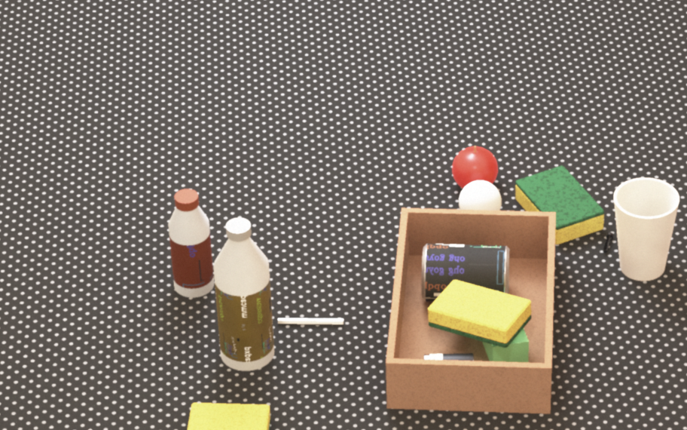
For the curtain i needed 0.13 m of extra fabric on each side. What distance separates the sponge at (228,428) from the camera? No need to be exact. 3 m.
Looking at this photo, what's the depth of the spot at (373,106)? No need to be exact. 3.6 m.
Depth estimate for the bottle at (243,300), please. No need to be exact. 3.1 m.
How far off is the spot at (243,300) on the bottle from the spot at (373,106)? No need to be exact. 0.6 m.
